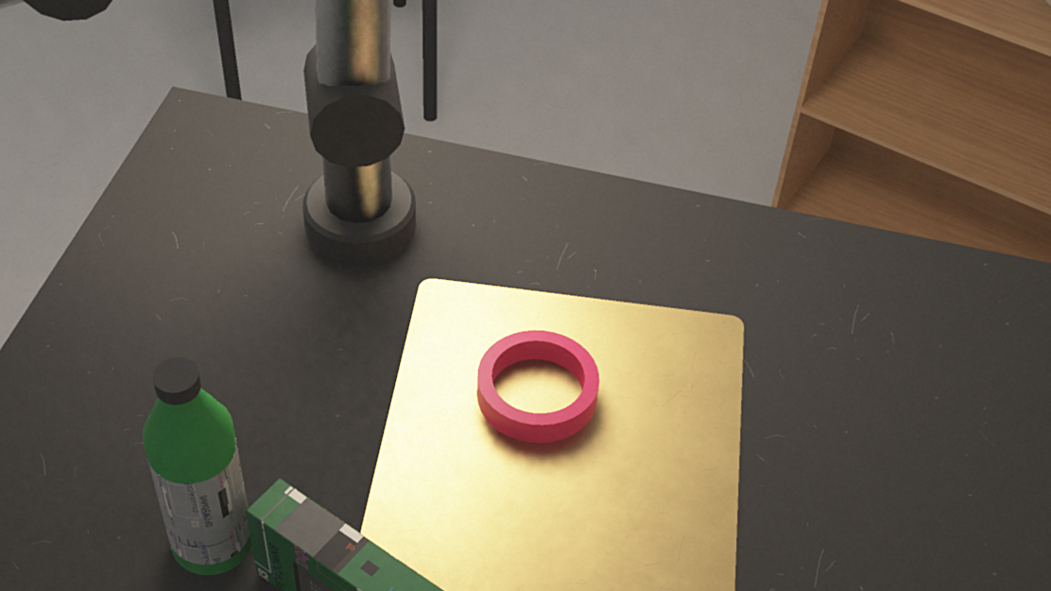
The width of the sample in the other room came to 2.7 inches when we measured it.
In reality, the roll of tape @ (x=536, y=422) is 4 inches wide.
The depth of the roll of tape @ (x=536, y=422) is 44 inches.
